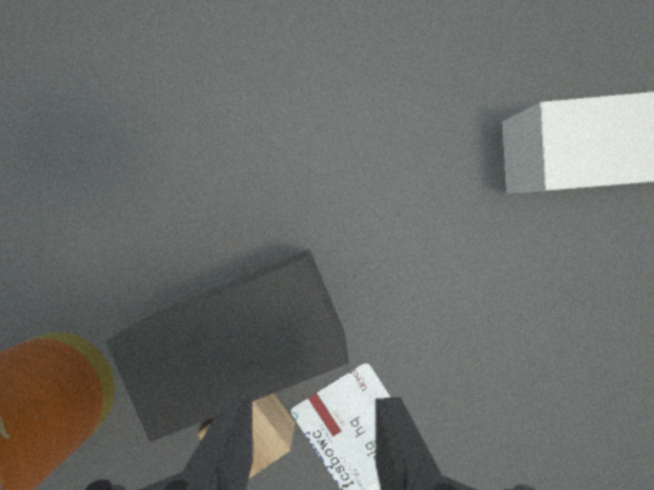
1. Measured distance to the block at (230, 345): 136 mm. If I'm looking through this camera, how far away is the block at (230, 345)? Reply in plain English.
The depth is 136 mm.
